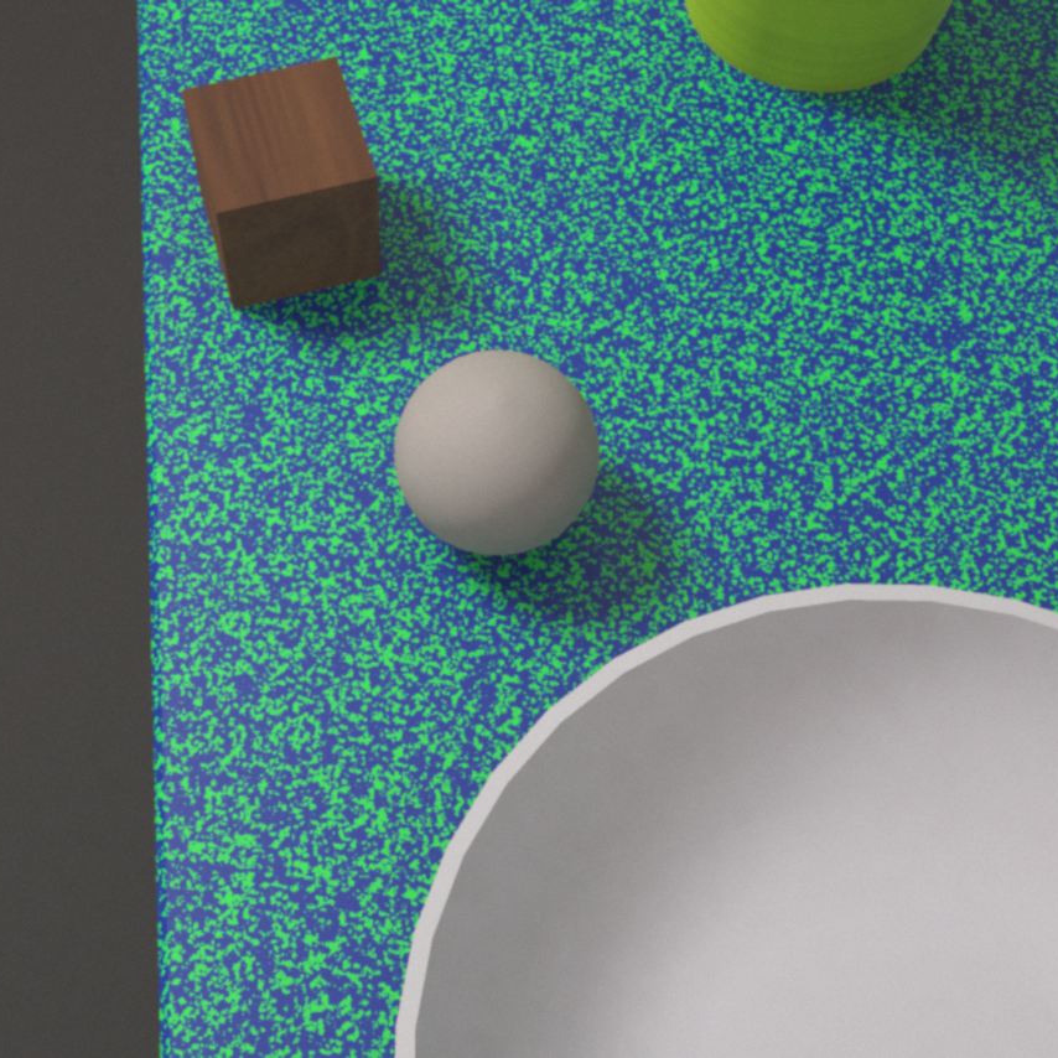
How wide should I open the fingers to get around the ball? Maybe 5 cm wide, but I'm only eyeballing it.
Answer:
3.9 cm
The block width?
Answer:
3.5 cm
